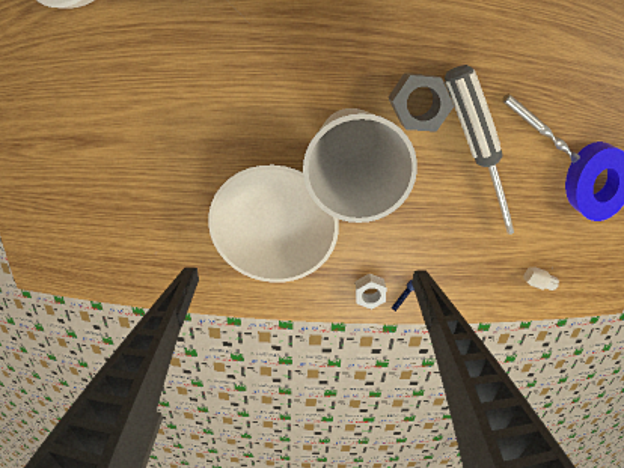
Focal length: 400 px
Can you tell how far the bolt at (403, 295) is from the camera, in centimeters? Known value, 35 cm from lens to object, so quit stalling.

35 cm

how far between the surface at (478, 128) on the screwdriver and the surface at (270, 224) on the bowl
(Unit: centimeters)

17.6 cm

